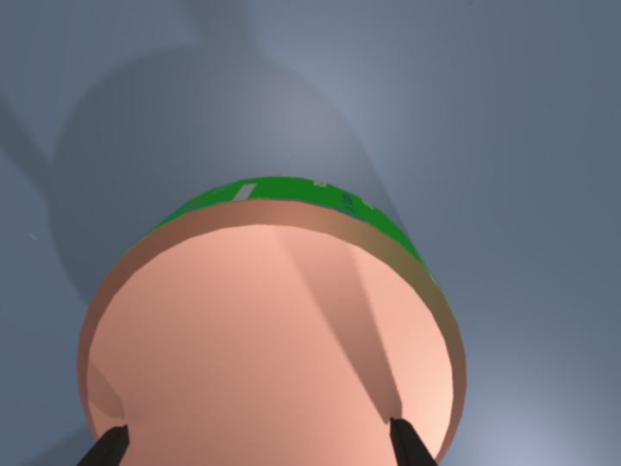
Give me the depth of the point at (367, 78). 12 centimetres
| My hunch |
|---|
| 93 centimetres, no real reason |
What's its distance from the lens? 12 centimetres
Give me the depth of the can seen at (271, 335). 10 centimetres
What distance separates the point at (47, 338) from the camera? 14 centimetres
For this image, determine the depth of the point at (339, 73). 12 centimetres
